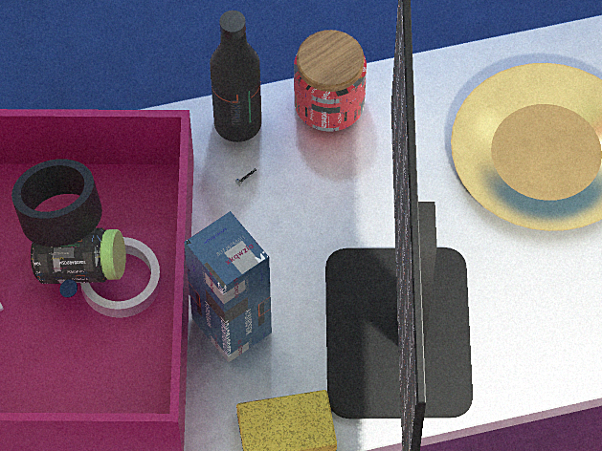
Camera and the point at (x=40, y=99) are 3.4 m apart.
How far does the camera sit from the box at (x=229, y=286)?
2.54 m.
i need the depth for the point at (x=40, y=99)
The camera is 3.4 m from the point at (x=40, y=99).
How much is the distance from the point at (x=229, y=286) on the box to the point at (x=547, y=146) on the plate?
Straight line: 0.55 m.
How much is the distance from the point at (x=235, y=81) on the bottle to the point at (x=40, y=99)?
I get 0.74 m.
